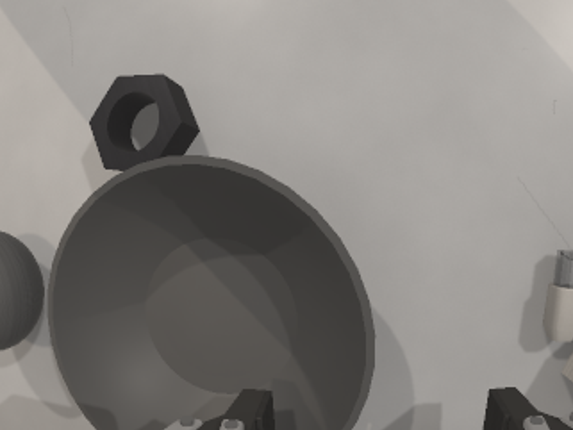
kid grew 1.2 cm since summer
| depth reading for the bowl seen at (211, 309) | 17.2 cm. |
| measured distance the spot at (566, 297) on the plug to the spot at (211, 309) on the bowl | 14.7 cm. |
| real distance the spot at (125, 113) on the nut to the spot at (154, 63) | 2.7 cm. |
